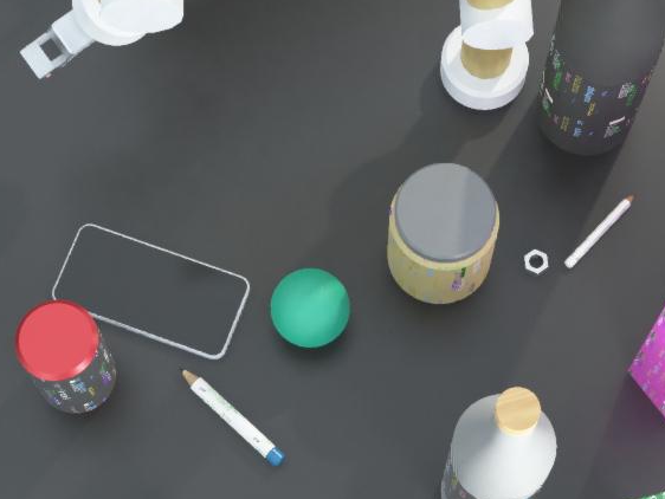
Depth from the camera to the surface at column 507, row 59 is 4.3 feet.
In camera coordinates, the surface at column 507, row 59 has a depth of 4.3 feet.
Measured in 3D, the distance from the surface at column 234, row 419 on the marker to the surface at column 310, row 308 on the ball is 0.3 feet.
